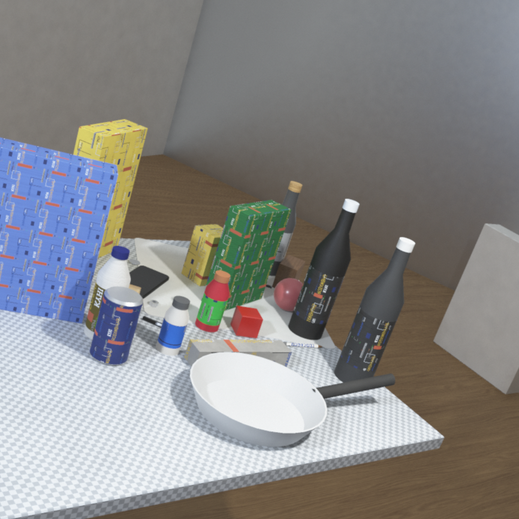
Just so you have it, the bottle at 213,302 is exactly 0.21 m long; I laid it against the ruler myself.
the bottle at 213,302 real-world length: 0.21 m
